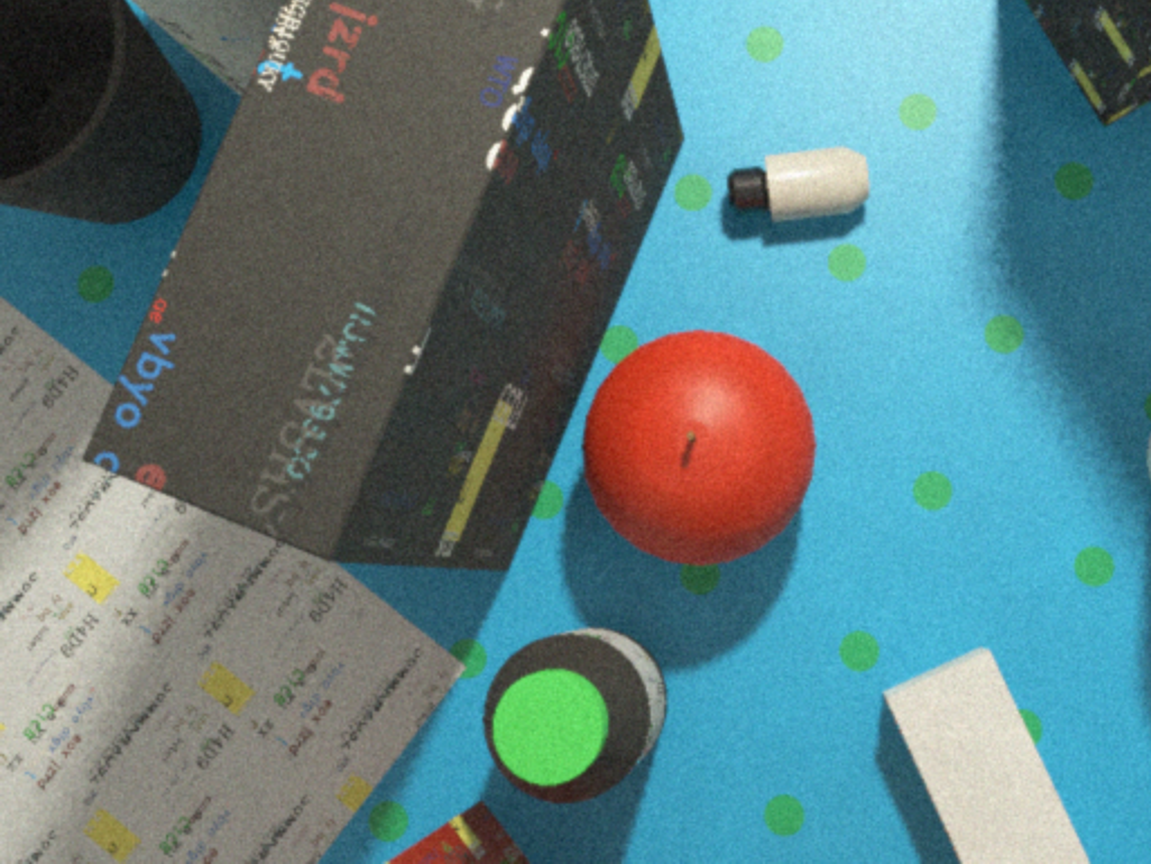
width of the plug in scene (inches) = 0.8
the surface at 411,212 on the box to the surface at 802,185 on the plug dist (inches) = 9
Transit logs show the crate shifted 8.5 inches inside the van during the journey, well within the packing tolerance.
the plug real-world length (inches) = 1.8
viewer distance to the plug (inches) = 22.9
